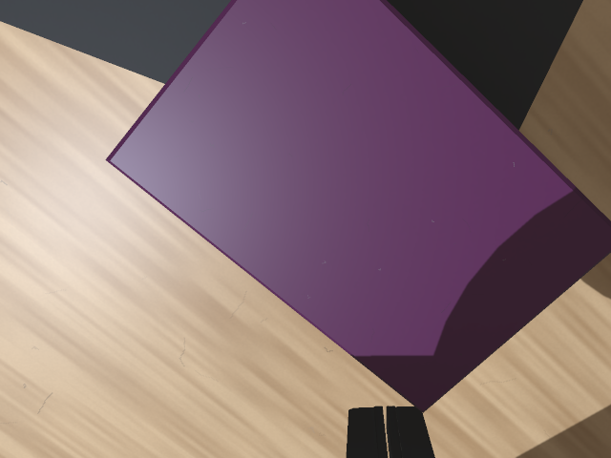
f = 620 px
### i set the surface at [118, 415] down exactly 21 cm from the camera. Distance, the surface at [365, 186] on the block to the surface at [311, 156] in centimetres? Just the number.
1

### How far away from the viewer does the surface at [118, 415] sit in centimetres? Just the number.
21

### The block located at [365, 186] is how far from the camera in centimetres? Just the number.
9.8

